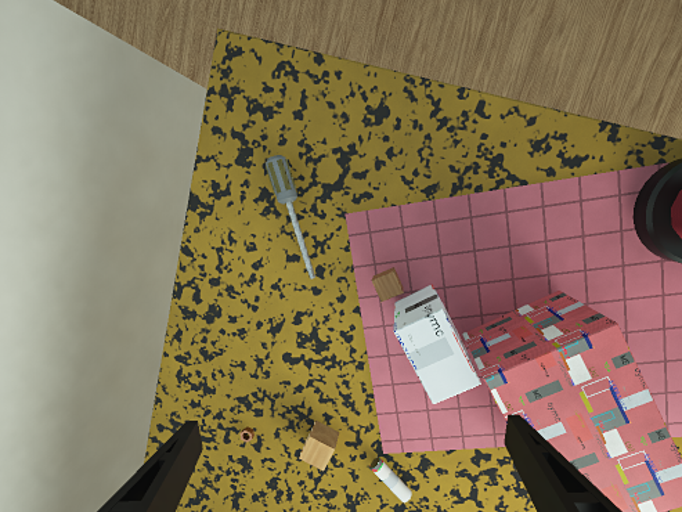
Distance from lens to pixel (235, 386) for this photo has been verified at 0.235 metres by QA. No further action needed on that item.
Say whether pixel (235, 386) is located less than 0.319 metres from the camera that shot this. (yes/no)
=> yes
